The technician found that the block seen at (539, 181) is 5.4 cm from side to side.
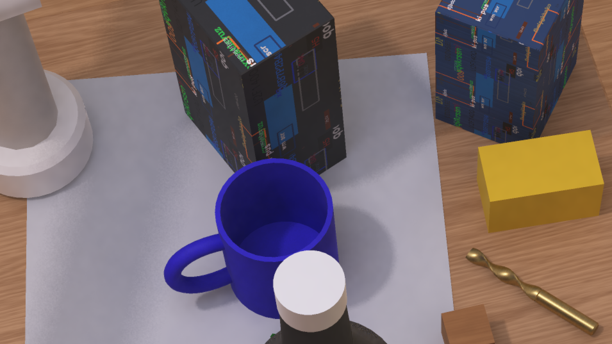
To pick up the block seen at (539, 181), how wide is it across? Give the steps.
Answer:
Actual span ≈ 5.4 cm, as given
So the width is 5.4 cm.
